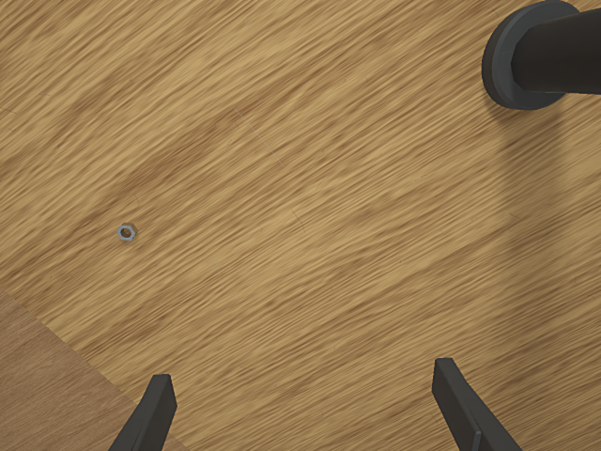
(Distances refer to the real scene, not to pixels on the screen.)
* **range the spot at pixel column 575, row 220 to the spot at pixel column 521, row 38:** 0.218 m
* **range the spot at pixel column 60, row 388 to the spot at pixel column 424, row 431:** 1.269 m
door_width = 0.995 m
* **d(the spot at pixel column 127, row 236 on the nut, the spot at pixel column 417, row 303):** 0.335 m
